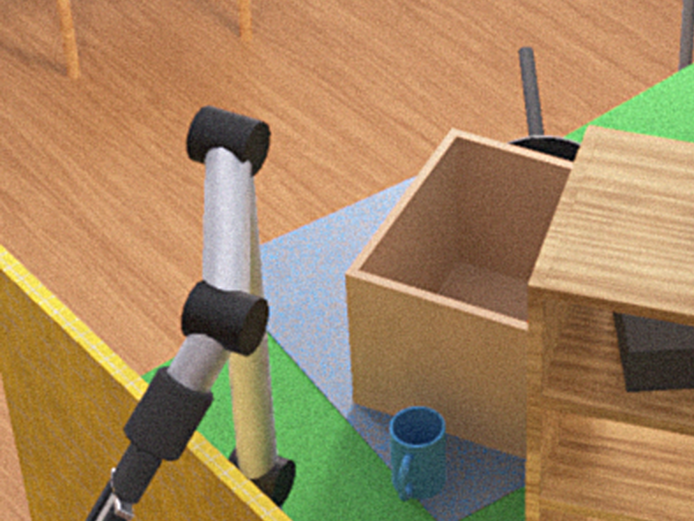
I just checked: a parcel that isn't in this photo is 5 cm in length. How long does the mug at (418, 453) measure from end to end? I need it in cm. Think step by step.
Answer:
Distance ≈ 263.0 cm
Opposite edges: (417, 407), (417, 498)
Size in the image = 498 − 407 = 91 px
Focal length ≈ 2200 px
Physical size = distance × size in the image / focal length = 263.0 × 91 / 2200 = 10.9 cm
